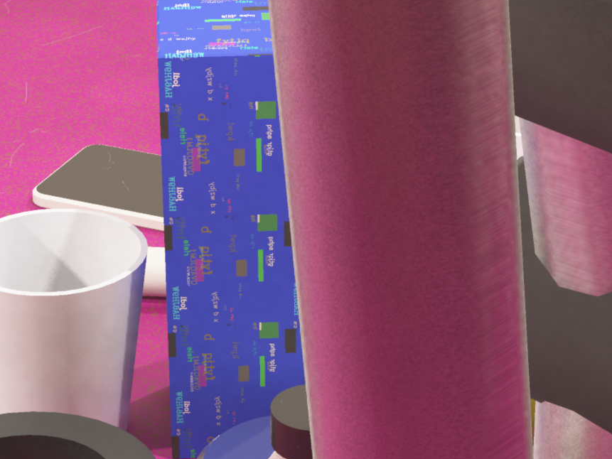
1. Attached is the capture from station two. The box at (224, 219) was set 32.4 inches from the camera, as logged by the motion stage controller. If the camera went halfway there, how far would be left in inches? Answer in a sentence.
It works out to 16.2 inches.
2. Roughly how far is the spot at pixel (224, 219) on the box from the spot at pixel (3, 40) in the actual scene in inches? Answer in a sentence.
It comes to 17.2 inches.
